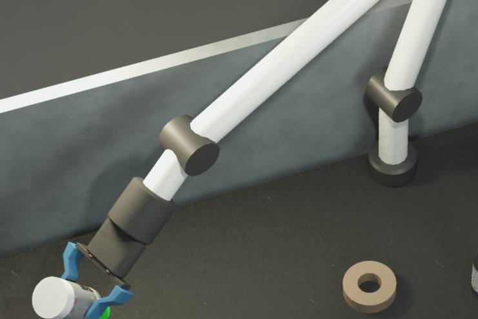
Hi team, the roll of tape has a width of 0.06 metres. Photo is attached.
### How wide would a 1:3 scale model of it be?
0.02 metres.

